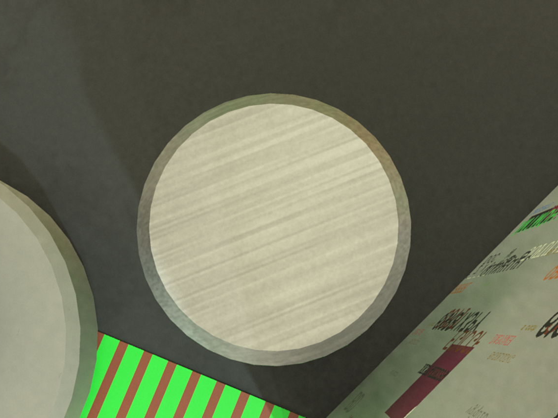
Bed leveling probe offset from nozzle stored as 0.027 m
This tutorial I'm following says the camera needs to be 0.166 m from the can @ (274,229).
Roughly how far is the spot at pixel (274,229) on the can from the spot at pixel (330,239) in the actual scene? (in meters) About 0.015 m.
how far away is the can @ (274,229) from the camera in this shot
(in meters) About 0.214 m.
